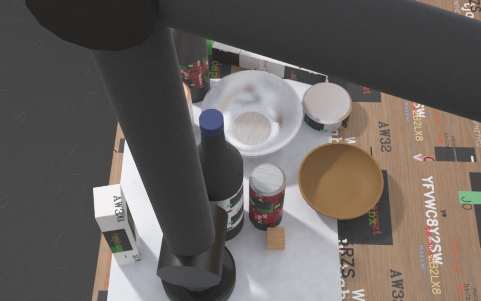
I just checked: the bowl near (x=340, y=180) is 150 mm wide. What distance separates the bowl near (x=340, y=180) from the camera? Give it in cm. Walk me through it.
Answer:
True span = 15.0 cm, as given
Opposite edges: (301, 161), (378, 199)
Span in the image = sqrt((378 - 301)^2 + (199 - 161)^2) = 86 px
Focal length: about 670 px
Depth = focal length * true span / span in the image = 670 * 15.0 / 86 = 116.9 cm
